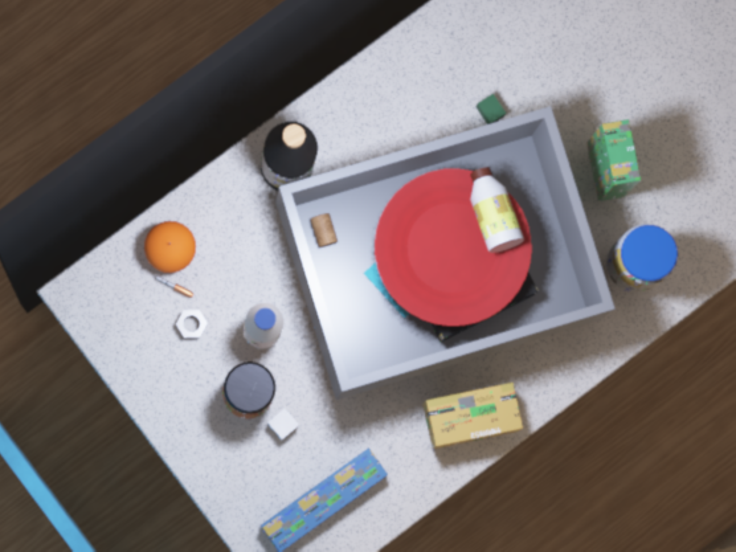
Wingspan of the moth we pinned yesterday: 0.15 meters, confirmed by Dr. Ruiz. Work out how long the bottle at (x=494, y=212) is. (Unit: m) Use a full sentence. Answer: The longest visible dimension of the bottle at (x=494, y=212) is 0.12 meters.
